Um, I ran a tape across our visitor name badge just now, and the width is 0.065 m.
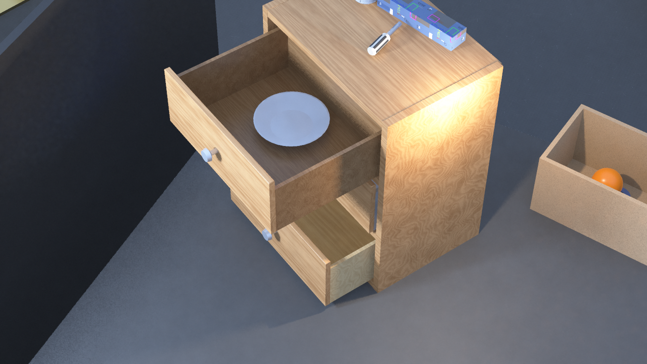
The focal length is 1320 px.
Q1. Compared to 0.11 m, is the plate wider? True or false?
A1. True.

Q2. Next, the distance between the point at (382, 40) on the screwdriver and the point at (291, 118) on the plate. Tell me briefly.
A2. roughly 0.26 m

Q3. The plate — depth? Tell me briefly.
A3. About 2.67 m from the camera.

